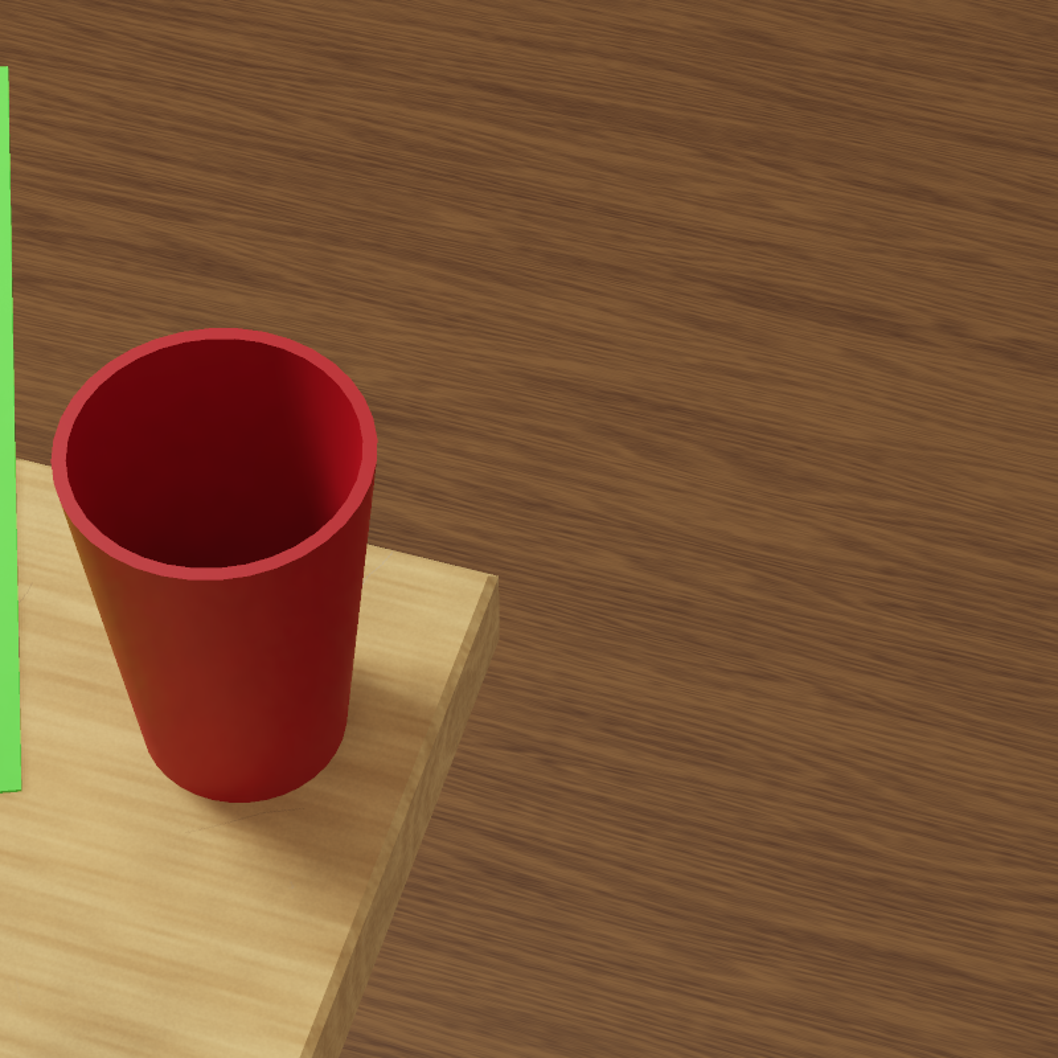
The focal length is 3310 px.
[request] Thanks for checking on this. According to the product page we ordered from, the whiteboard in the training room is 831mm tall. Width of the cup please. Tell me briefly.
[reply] The physical width of the cup comes out to 61mm.
